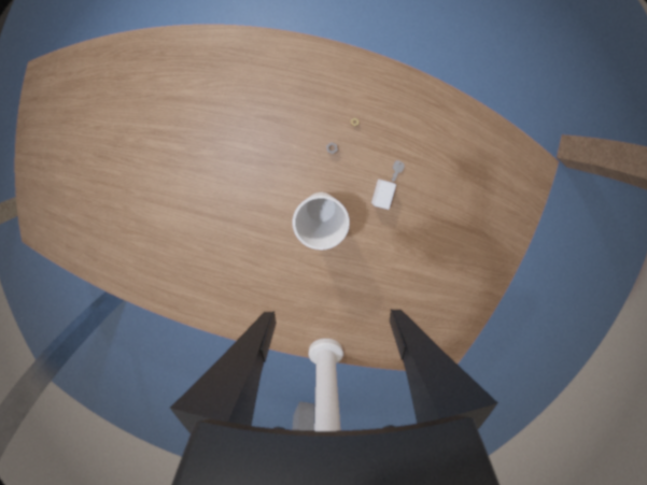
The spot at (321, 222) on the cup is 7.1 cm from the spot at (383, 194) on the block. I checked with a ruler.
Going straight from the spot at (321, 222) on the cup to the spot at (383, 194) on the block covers 7.1 cm.
